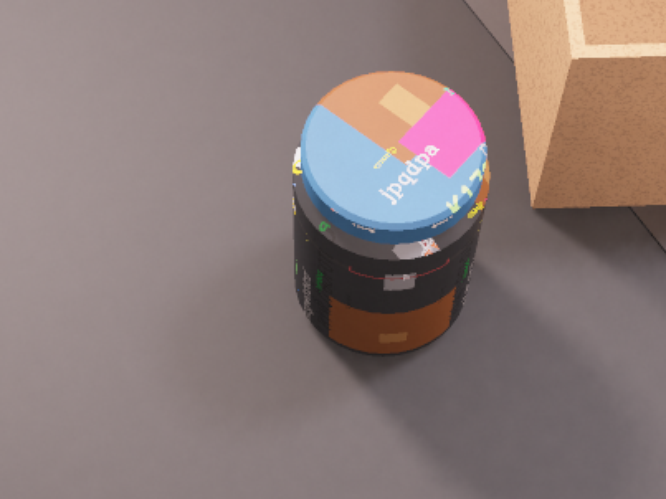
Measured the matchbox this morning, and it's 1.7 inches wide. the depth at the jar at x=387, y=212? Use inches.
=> 22.5
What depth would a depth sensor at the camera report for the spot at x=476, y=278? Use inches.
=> 27.2
